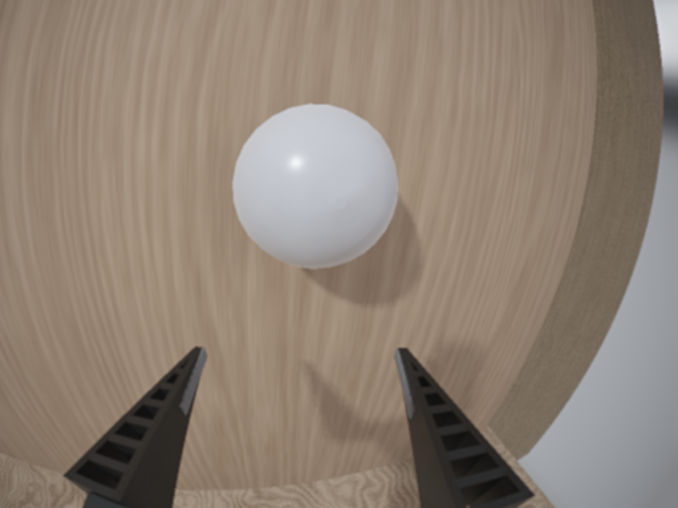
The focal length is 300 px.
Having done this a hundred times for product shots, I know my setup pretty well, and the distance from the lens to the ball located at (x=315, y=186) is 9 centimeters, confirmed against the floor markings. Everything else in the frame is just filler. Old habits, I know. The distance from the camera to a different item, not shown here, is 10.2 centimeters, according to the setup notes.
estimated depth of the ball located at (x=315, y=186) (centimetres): 9
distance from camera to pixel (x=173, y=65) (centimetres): 11.2
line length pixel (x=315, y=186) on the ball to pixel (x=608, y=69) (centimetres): 274.6
